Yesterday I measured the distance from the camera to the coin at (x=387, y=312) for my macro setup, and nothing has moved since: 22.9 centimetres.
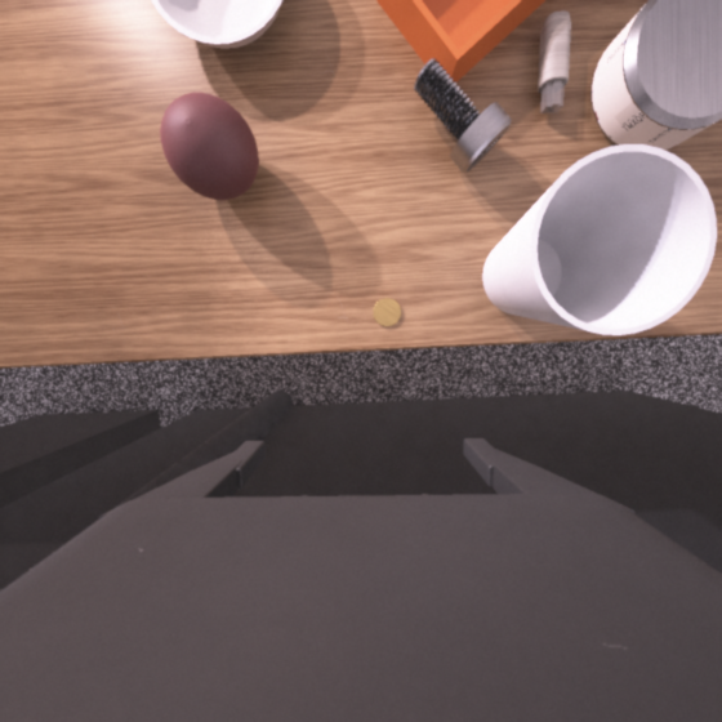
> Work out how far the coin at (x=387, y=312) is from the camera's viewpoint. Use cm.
22.9 cm.
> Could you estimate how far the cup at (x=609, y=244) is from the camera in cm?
18.4 cm.
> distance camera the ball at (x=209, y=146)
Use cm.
17 cm.
